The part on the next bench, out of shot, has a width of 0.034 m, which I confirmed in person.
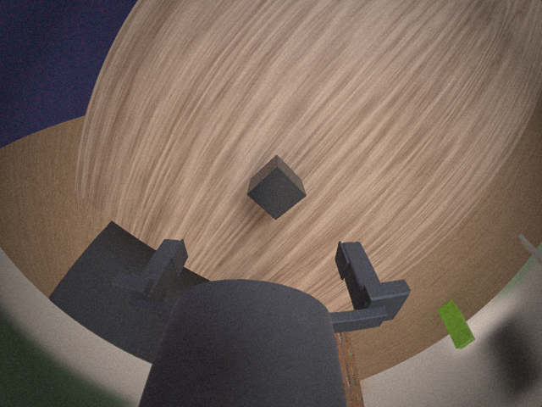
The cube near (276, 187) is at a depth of 0.209 m.
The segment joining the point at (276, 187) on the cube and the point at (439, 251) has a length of 1.657 m.
